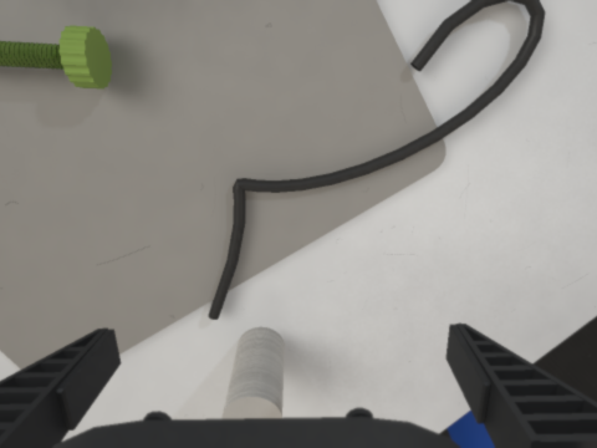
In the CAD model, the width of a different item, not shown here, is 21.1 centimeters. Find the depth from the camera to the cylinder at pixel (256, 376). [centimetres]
19.4
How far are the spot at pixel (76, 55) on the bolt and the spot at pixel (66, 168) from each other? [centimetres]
6.1
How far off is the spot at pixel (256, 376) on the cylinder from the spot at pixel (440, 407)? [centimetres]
13.8
